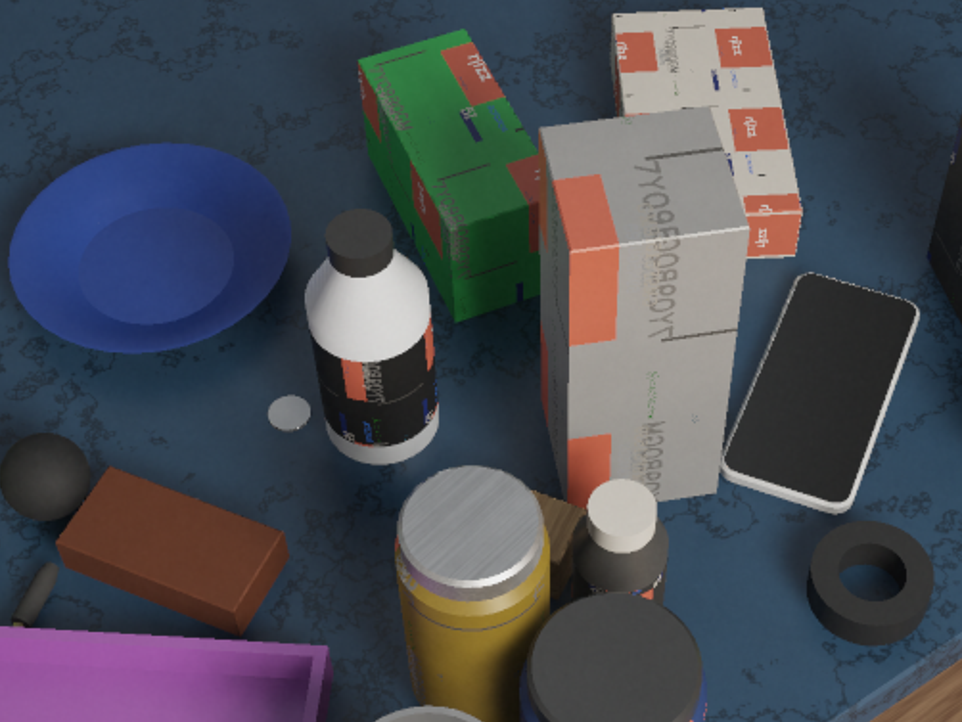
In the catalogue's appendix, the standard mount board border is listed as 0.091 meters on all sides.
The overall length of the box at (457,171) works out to 0.151 meters.
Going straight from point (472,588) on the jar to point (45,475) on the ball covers 0.255 meters.
